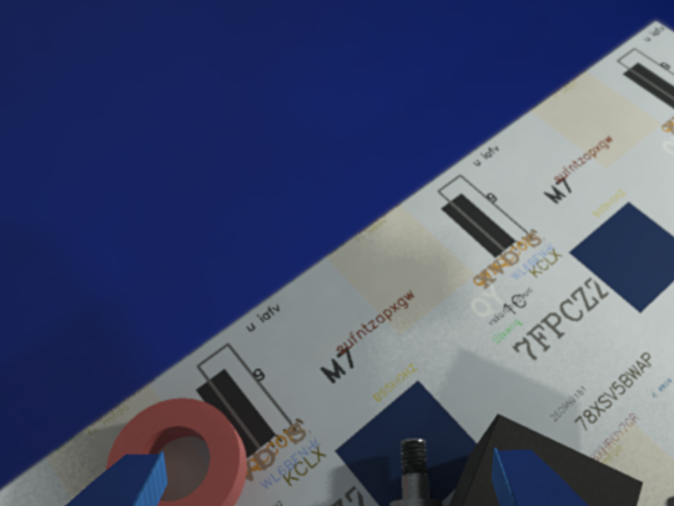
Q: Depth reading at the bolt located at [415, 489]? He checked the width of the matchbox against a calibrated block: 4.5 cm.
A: about 25.9 cm
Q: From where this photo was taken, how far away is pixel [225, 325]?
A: about 98.9 cm
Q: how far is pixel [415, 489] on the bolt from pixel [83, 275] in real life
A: about 91.5 cm
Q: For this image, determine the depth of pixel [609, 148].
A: about 37.2 cm
